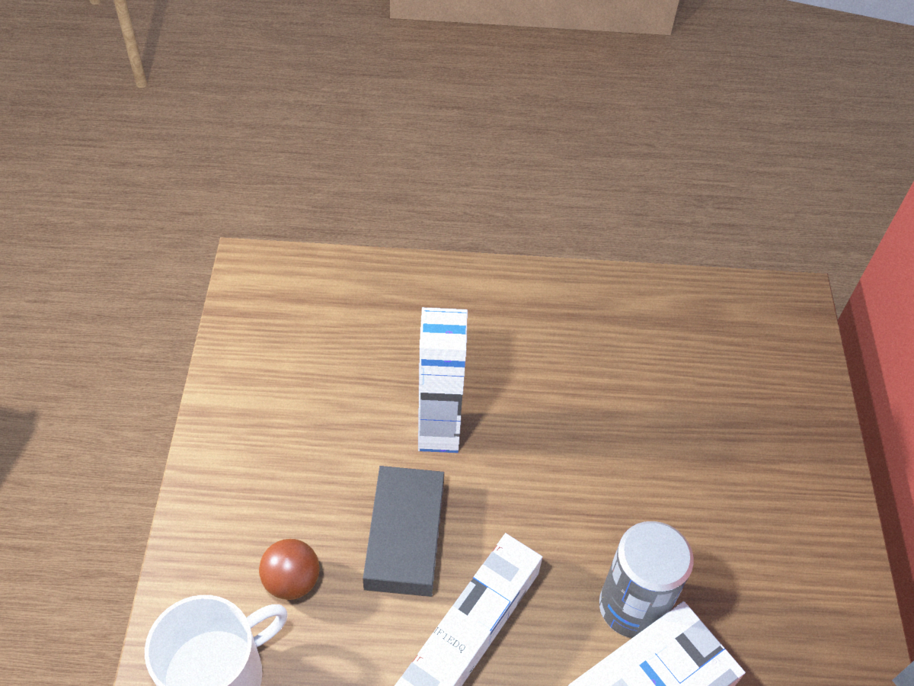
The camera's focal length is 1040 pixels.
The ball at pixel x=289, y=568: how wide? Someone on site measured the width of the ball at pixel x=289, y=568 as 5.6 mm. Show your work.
5.6 mm can't be right, so I'll go by the picture.
Depth ≈ 97.6 cm
Edges: (259, 569), (319, 569)
Size in pixels = 319 − 259 = 60 px
Real size = depth × size in pixels / focal length = 97.6 × 60 / 1040 = 5.6 cm
